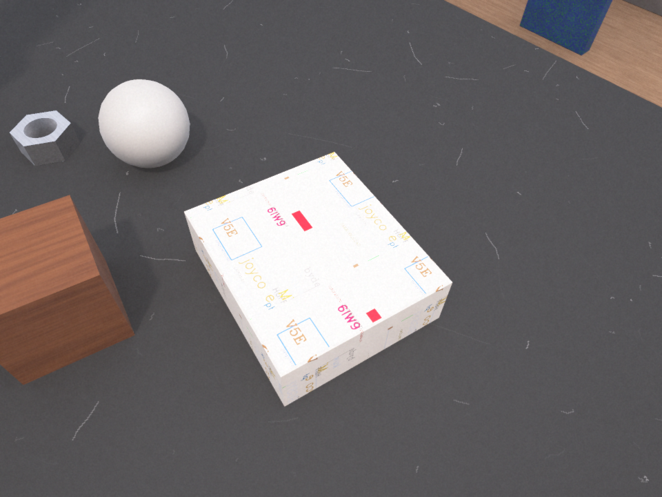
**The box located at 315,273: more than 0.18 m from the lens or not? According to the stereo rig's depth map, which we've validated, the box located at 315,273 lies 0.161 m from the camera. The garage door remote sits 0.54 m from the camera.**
no

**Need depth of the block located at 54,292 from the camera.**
0.14 m

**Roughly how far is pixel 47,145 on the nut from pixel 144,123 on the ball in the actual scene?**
0.052 m

